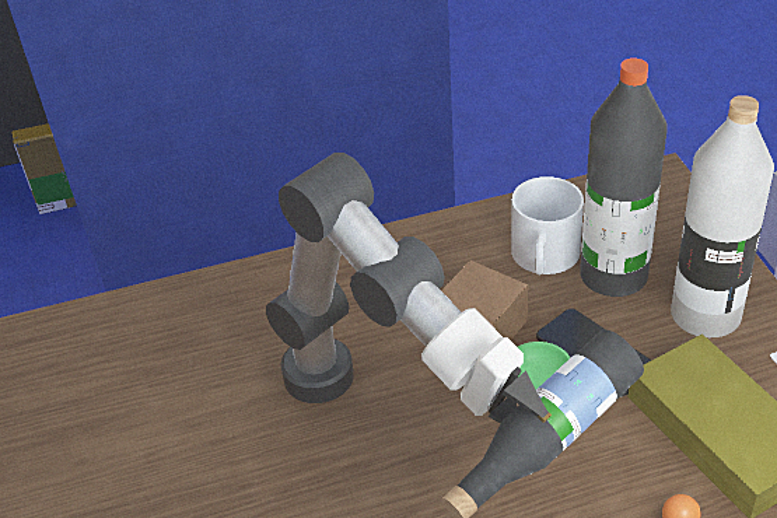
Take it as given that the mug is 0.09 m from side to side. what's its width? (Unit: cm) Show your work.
Actual size = 9.0 cm (given)
Answer: 9.0 cm
